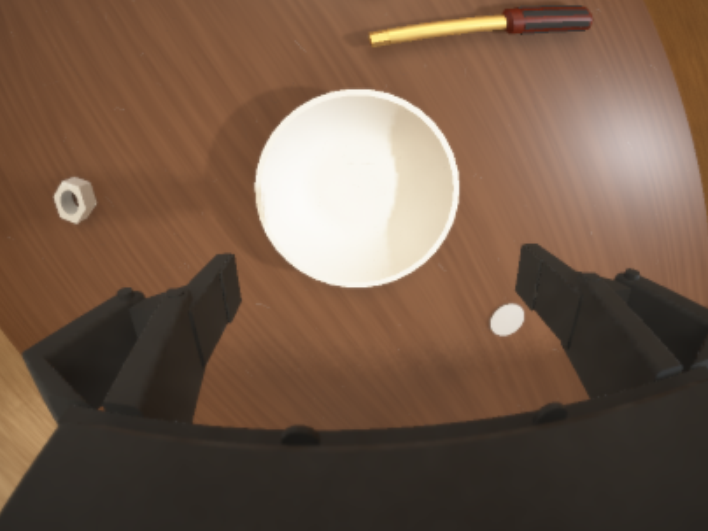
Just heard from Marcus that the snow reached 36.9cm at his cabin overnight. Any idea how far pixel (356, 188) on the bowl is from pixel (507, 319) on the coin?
roughly 13.8cm
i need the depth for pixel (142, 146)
roughly 20.3cm
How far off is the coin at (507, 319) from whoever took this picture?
roughly 25.3cm
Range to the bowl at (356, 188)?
roughly 21.3cm
